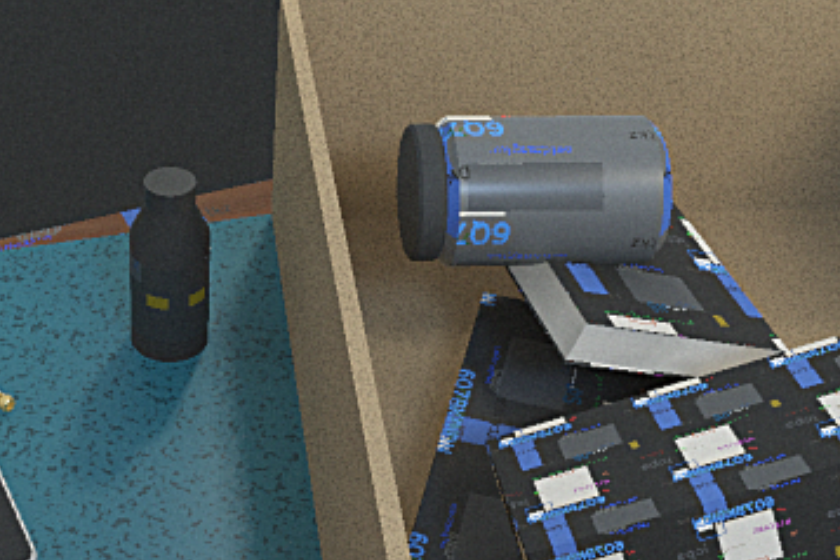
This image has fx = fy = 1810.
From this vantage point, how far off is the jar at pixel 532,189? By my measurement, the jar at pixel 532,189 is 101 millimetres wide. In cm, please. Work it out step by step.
Physical size ≈ 10.1 cm (your figure)
Edge pixels: (535, 116), (535, 264)
Size in the image = 264 - 116 = 148 px
Distance from the camera = focal length × physical size / size in the image = 1810 × 10.1 / 148 = 123.5 cm
